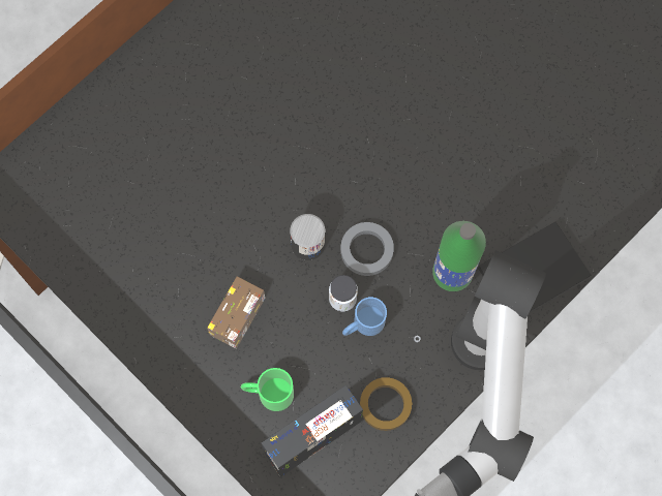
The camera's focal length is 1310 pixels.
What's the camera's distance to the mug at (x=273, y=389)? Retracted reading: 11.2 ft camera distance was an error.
About 9.1 ft
